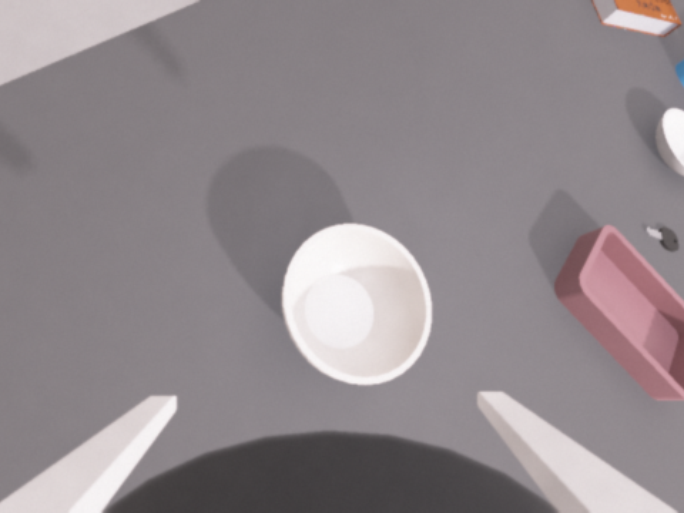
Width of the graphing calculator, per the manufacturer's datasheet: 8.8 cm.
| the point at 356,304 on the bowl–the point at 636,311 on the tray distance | 24.3 cm |
